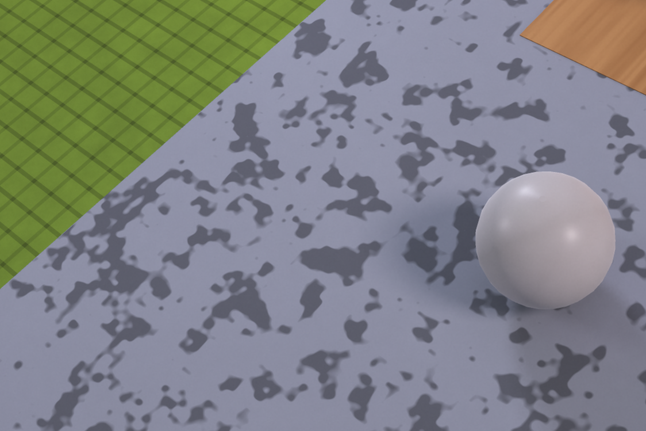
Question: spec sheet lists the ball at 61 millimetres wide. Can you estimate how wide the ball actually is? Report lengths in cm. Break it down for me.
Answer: True size = 6.1 cm (from the question)
There's nothing to calculate: the width is 6.1 cm.
